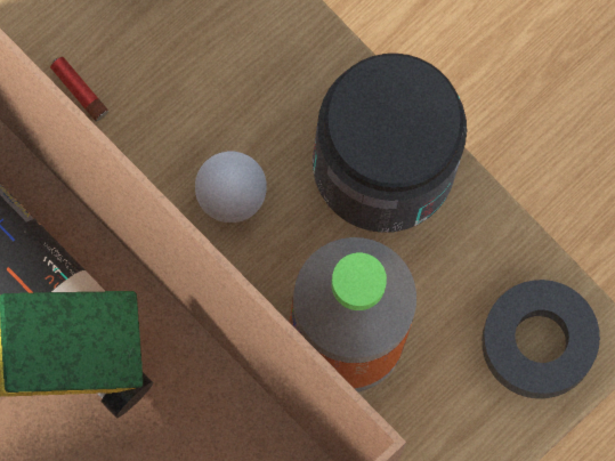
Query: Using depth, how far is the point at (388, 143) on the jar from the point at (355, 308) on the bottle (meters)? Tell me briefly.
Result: About 0.12 m, straight-line.
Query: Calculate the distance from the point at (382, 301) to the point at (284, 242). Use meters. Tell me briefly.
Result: Roughly 0.16 m.
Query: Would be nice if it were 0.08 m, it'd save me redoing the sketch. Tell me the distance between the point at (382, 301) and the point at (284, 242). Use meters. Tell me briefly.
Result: Looks like 0.16 m.
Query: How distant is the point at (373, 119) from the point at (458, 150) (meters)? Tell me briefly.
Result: roughly 0.05 m
